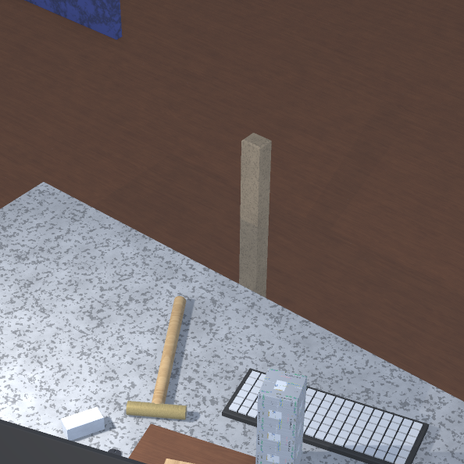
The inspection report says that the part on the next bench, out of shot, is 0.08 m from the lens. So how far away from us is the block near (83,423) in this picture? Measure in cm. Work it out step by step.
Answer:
True span ≈ 7.6 cm
Edges: (62, 430), (102, 417)
Apparent span = sqrt((102 - 62)^2 + (430 - 417)^2) = 42 px
Focal length ≈ 1220 px
Depth = focal length * true span / apparent span = 1220 * 7.6 / 42 = 220.8 cm
